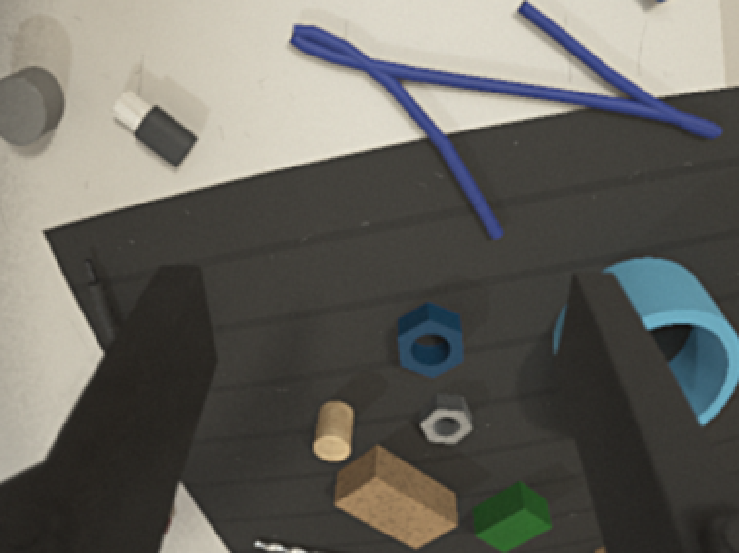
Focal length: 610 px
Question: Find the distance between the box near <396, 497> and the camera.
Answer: 0.351 m

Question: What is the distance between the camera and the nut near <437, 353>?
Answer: 0.319 m

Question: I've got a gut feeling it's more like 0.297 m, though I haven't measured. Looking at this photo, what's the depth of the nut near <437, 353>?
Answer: 0.319 m

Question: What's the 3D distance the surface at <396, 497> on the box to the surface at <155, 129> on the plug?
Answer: 0.245 m

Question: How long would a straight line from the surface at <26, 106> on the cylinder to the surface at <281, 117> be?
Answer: 0.123 m

